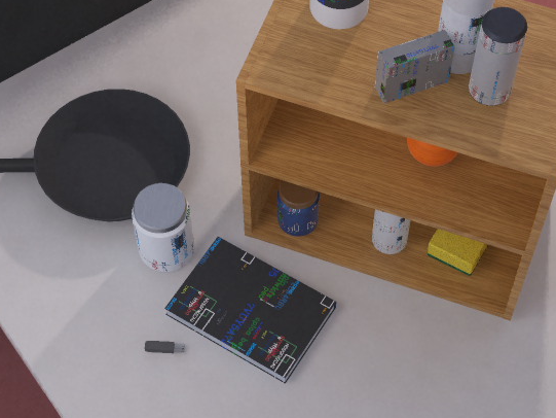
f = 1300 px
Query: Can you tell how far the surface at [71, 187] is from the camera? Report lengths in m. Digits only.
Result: 2.01
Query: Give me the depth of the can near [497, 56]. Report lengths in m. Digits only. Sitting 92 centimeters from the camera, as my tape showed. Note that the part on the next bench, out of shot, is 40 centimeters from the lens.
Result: 0.92
